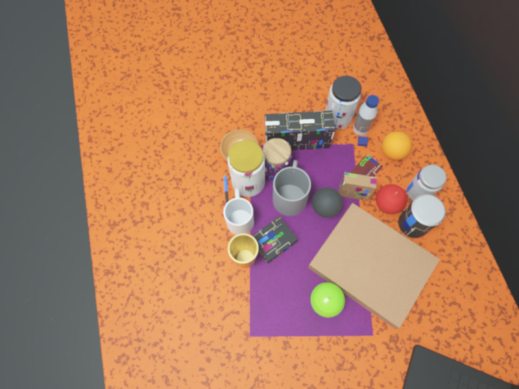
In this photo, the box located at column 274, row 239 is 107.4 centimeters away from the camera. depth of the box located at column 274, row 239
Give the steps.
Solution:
Depth ~ 107.4 cm (from the question)
Answer: 107.4 cm
